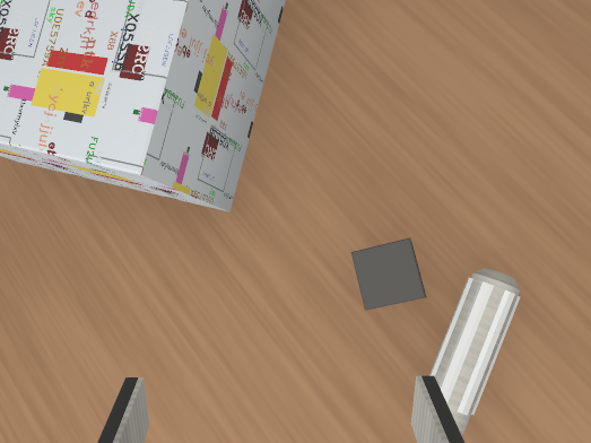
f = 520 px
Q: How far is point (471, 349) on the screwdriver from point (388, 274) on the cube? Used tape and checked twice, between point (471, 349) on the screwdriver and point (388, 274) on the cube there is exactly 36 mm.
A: 36 mm.
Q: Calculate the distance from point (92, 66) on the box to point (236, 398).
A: 134 mm.
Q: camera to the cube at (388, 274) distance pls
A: 176 mm.
